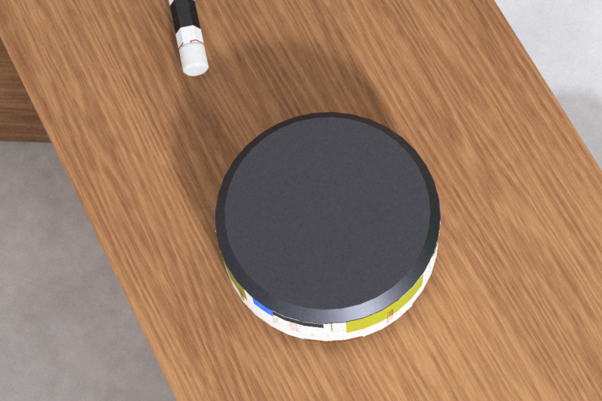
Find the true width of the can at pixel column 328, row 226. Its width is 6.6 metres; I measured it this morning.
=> 6.6 metres can't be right. It looks like about 0.084 metres.
